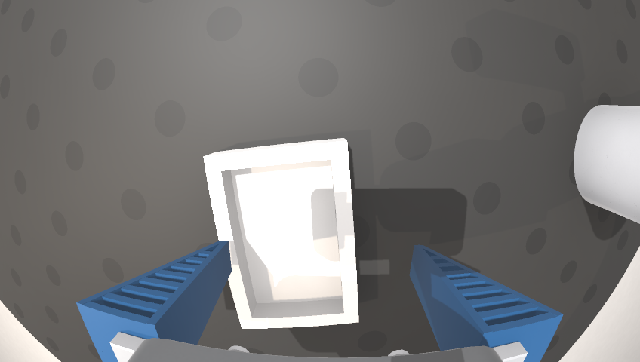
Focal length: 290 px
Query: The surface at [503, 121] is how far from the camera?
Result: 0.13 metres
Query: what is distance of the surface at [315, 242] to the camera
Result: 0.14 metres
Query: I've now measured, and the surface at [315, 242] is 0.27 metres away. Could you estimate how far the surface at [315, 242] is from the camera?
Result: 0.27 metres
